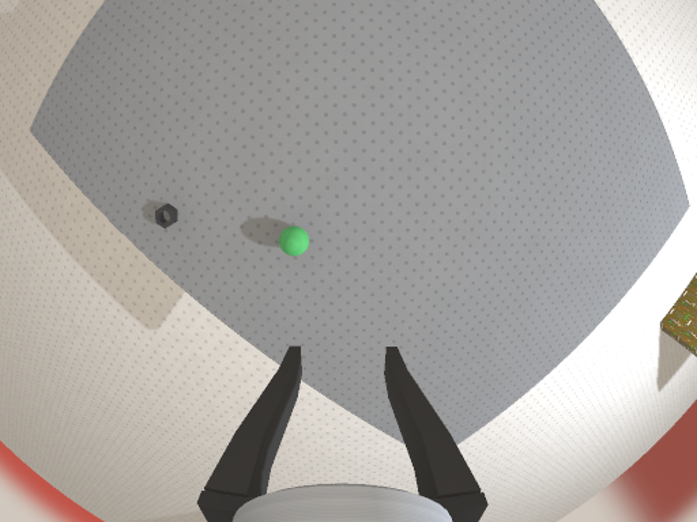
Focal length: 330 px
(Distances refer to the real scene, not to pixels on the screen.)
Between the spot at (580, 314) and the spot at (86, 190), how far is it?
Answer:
~96.7 cm
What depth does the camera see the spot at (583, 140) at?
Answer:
~44.8 cm
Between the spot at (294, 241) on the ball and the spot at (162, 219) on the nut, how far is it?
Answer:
~21.9 cm
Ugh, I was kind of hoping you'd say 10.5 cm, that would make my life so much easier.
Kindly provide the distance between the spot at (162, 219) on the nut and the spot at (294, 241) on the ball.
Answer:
~21.9 cm
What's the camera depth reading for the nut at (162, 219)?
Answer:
~45.9 cm
